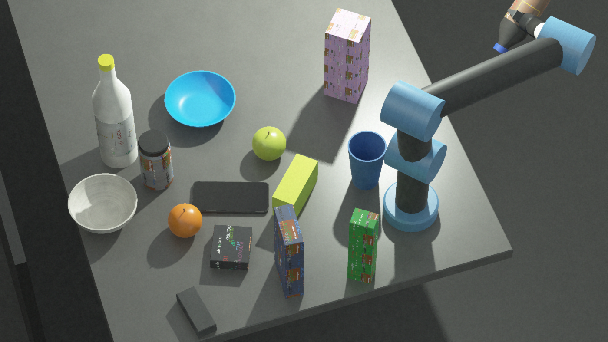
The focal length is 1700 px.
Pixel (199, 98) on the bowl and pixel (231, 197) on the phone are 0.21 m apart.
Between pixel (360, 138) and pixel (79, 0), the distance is 0.6 m.
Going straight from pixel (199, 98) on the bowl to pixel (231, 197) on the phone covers 0.21 m.
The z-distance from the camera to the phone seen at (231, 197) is 2.71 m.
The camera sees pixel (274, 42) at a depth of 2.9 m.
